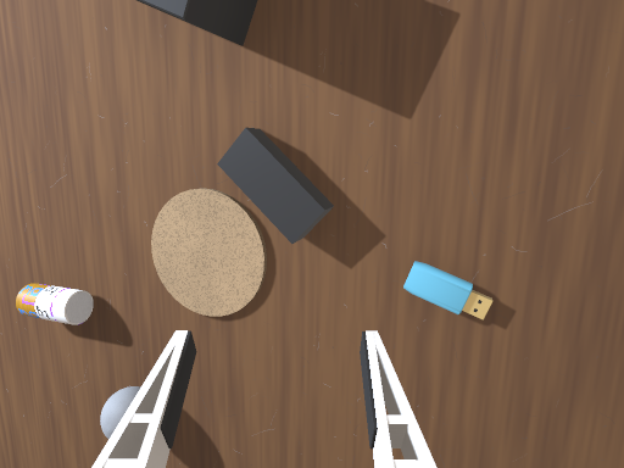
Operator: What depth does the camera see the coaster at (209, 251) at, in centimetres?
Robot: 28
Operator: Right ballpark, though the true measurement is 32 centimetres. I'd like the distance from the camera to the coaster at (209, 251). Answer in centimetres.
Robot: 32
